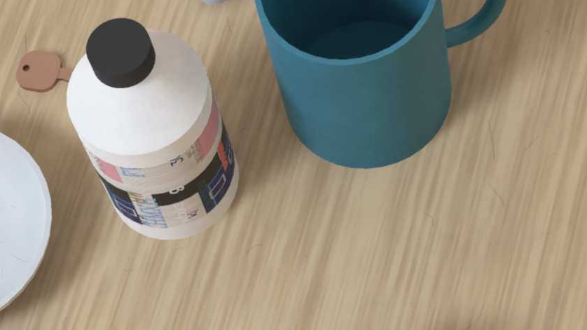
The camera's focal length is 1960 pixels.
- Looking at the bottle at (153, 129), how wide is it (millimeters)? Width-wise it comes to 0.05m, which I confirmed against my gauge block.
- It's 50 millimeters.
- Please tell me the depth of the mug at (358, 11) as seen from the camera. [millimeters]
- That's 779 millimeters.
